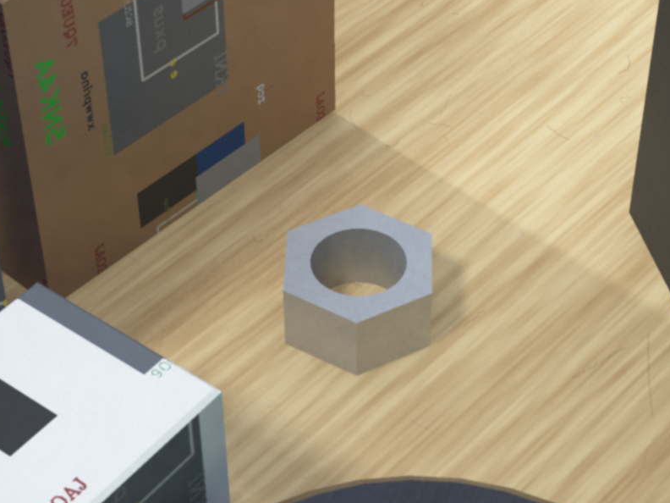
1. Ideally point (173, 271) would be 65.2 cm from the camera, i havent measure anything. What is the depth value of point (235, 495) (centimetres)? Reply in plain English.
The z-distance from the camera to point (235, 495) is 30.5 centimeters.
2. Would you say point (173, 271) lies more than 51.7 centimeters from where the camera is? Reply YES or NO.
NO
